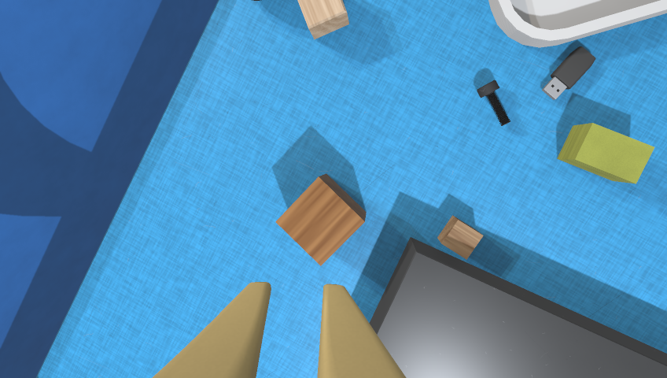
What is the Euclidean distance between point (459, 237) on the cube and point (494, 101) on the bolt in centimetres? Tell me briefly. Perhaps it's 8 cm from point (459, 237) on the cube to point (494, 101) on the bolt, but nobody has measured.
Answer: They're about 10.7 cm apart.
